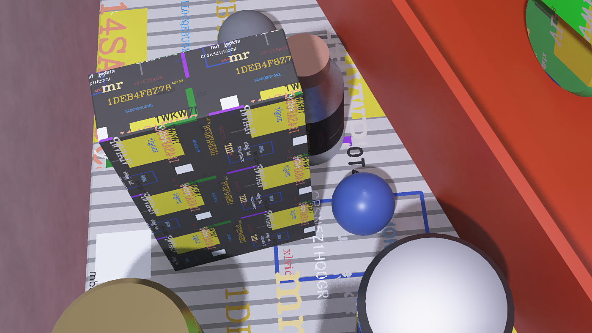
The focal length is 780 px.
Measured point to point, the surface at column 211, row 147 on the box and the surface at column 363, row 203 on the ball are 5.2 inches apart.
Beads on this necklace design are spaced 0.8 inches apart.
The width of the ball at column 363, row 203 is 1.5 inches.
